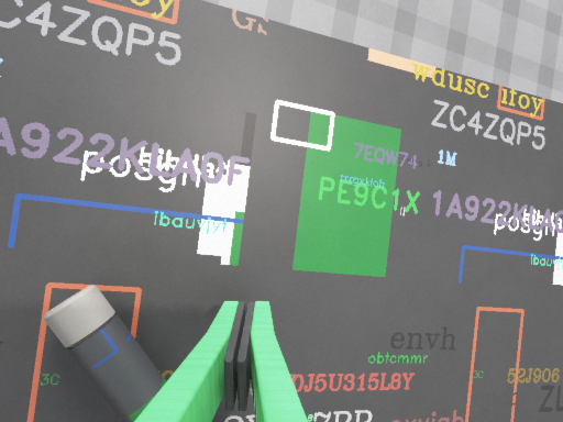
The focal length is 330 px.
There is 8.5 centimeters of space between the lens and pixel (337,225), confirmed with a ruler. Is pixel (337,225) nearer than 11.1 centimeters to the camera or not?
Yes
